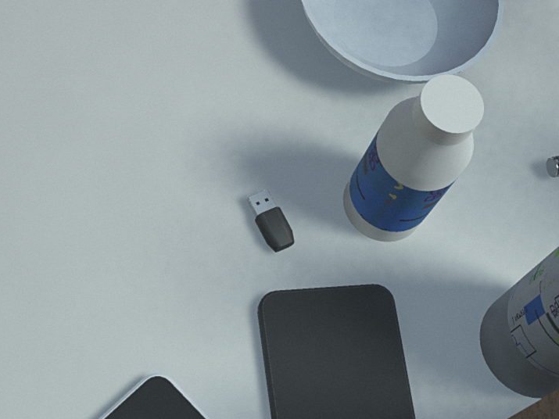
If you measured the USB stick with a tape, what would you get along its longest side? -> Estimated 1.4 in.
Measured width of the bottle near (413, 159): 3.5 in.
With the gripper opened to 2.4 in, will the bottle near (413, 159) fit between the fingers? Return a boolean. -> false
